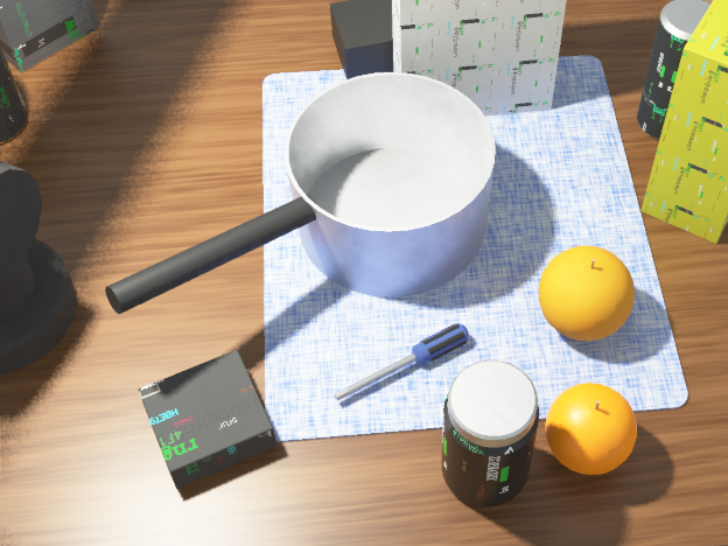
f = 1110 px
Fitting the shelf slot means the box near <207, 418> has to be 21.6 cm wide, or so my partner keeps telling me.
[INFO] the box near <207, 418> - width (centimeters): 7.8
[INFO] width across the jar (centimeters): 6.3
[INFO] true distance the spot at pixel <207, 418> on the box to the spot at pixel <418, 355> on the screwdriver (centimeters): 16.9
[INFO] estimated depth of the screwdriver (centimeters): 87.2
